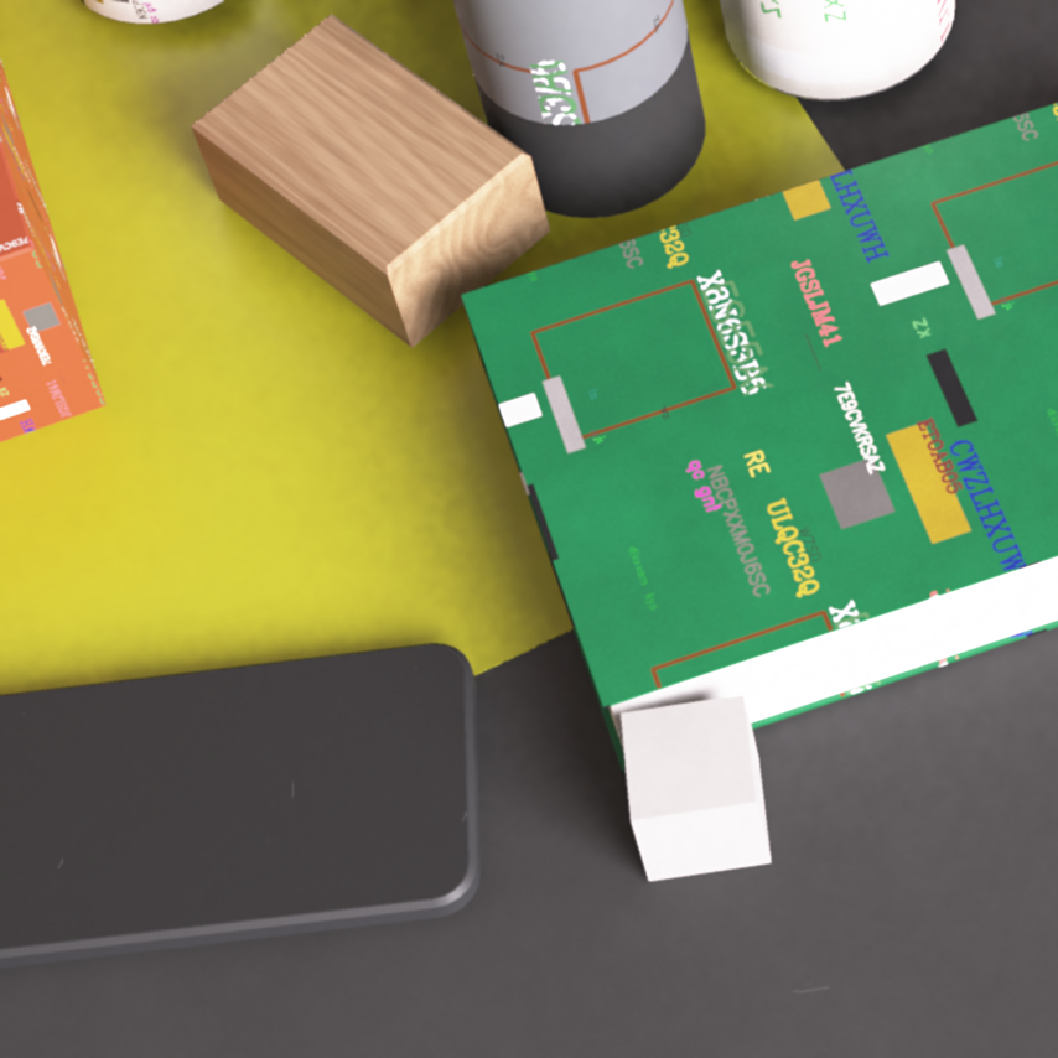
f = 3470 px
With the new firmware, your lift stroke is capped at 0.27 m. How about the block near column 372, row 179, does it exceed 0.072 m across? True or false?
False.

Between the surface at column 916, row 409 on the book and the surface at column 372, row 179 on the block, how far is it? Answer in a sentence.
I get 0.169 m.

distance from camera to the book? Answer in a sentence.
The camera is 0.877 m from the book.

